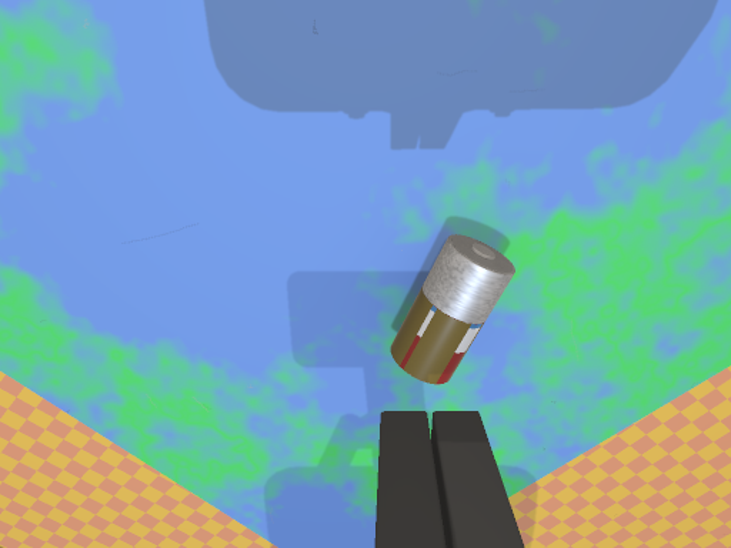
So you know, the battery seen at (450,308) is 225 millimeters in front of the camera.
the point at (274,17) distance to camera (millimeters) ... 202
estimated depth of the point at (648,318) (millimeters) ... 264
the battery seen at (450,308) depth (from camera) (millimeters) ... 225
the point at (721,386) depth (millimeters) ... 286
